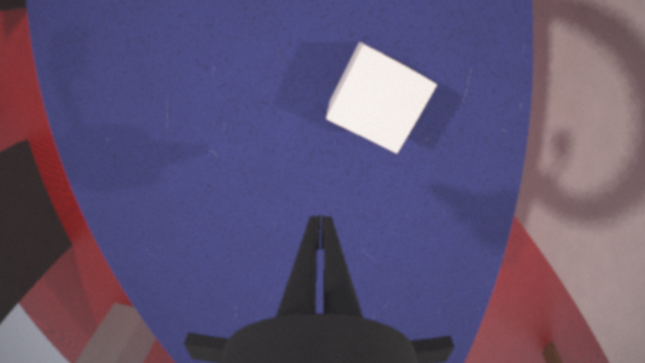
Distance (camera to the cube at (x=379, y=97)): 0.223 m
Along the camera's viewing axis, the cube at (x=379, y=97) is 0.223 m out.
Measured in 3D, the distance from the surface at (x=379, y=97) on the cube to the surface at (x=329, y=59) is 0.078 m.
